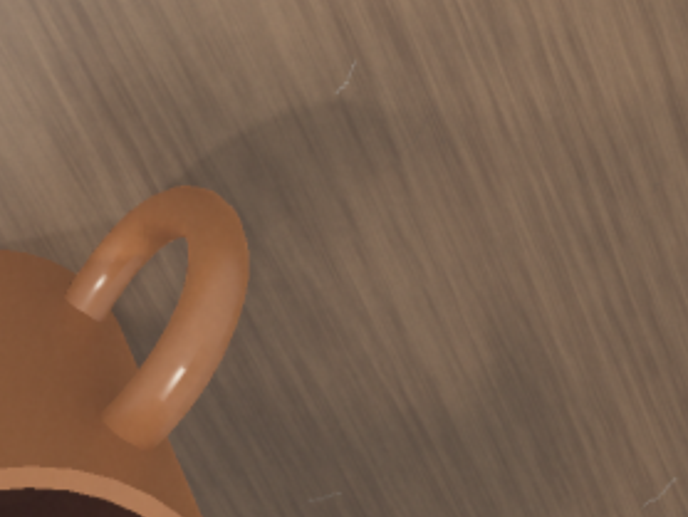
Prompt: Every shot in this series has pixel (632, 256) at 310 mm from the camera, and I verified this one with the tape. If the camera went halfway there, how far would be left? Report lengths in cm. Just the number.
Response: 15.5

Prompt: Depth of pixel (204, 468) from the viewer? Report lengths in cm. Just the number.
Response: 28.1

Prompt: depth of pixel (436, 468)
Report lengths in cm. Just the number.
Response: 30.7

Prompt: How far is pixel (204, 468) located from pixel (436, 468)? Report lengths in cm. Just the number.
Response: 6.9

